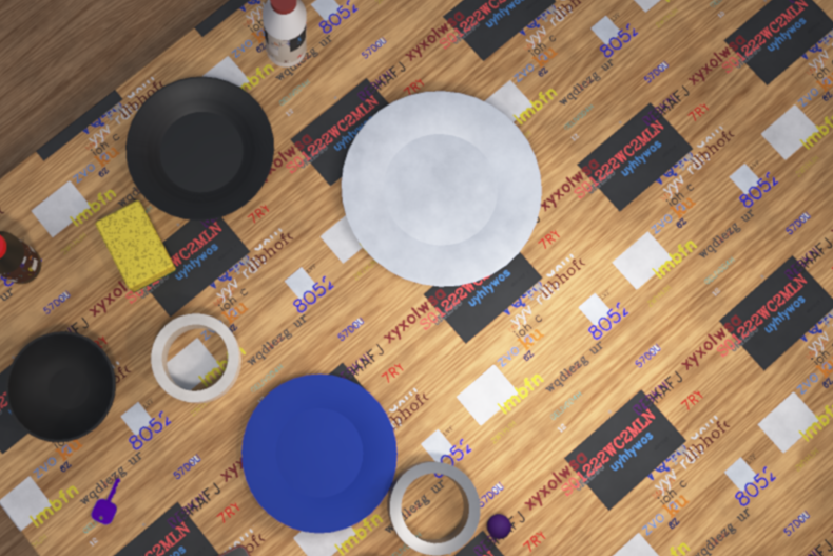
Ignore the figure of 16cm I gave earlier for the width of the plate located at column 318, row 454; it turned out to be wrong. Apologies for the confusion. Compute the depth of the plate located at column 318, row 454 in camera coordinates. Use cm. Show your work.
Real size: about 17.9 cm
Edges: (241, 454), (396, 454)
Size in pixels = 396 - 241 = 155 px
Focal length: about 1120 px
Depth = focal length * real size / size in pixels = 1120 * 17.9 / 155 = 129.3 cm
